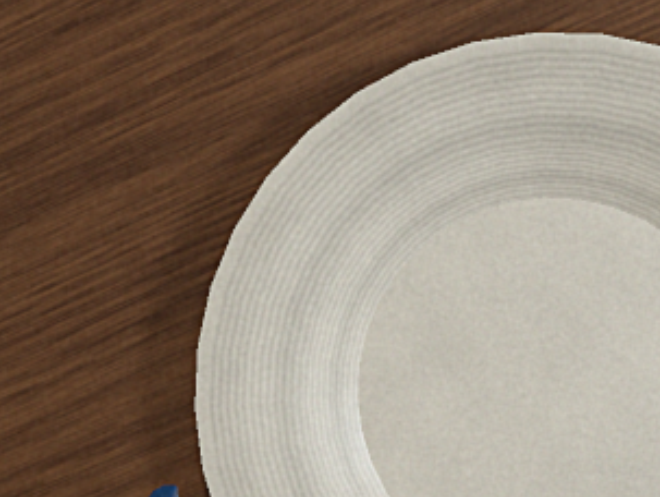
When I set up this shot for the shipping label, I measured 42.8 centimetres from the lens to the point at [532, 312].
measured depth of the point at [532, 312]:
42.8 centimetres
